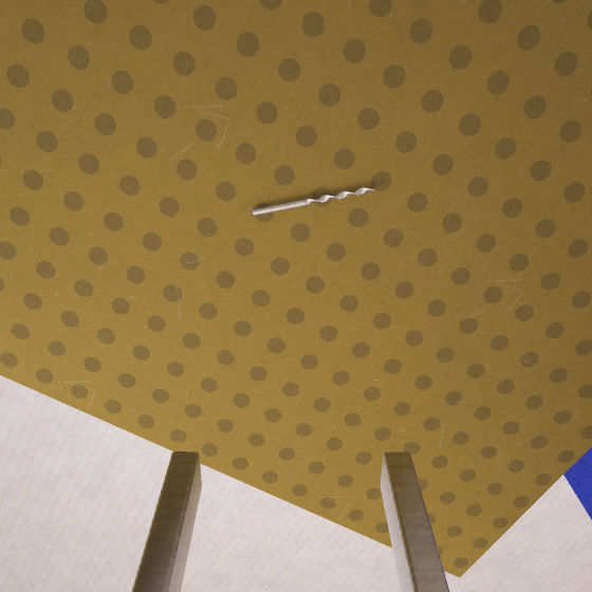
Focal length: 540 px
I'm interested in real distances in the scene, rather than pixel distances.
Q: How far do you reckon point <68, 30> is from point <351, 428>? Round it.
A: About 28 centimeters.
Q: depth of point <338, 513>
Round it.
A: About 39 centimeters.
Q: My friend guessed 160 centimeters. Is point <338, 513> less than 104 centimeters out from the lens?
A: Yep.
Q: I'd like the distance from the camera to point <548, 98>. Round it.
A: About 27 centimeters.
